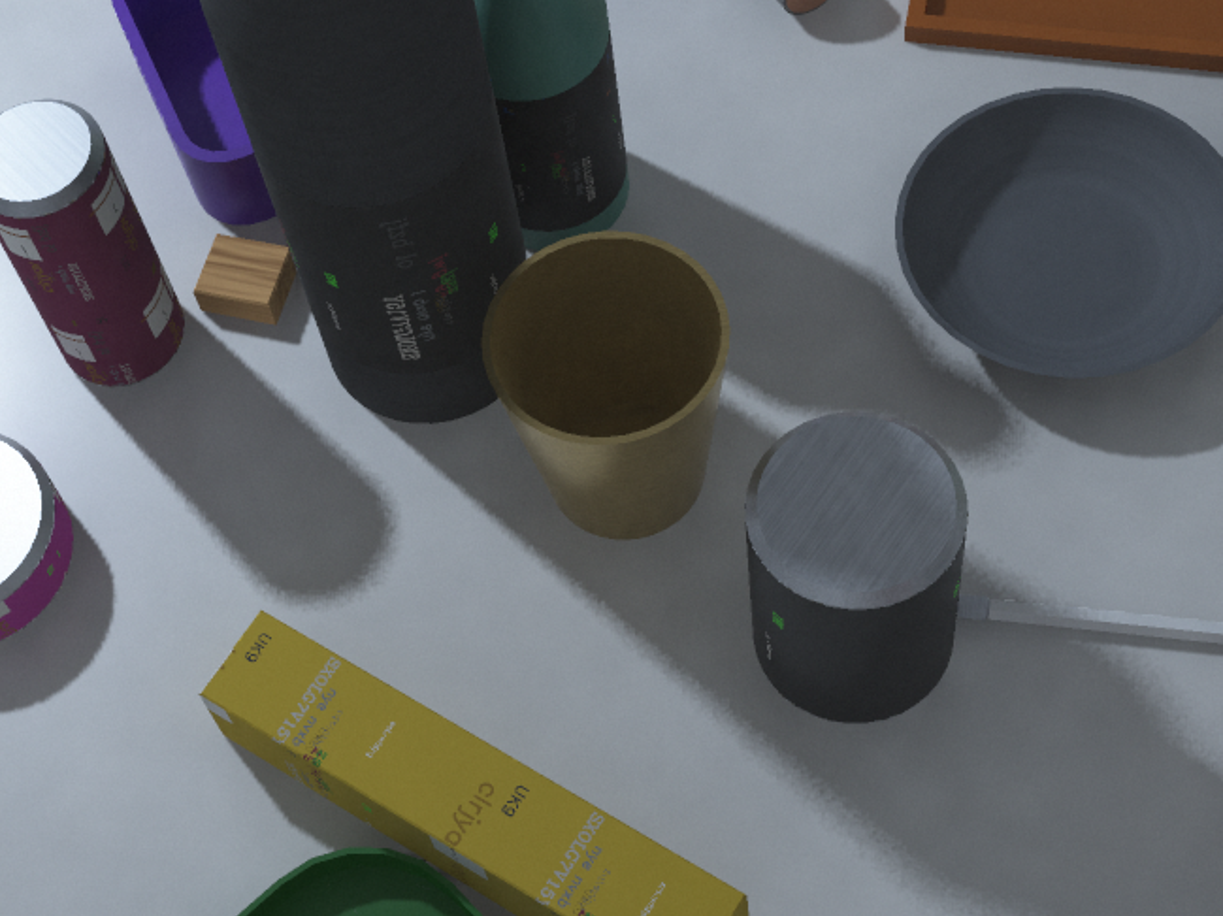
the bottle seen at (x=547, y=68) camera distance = 88.2 cm
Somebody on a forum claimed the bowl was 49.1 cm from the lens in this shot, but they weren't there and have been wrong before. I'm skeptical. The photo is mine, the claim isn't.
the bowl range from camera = 95.5 cm
